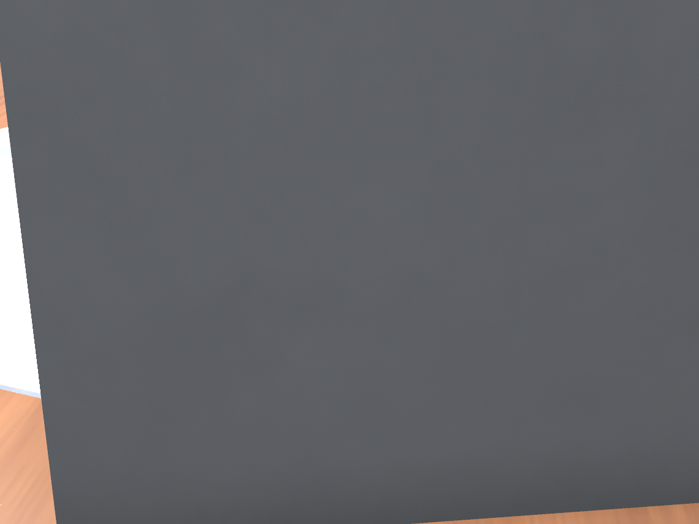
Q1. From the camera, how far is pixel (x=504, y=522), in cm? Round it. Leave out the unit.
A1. 41

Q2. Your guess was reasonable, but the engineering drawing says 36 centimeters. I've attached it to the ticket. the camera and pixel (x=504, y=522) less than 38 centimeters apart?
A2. yes

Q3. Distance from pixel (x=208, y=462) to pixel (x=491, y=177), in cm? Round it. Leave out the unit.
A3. 14

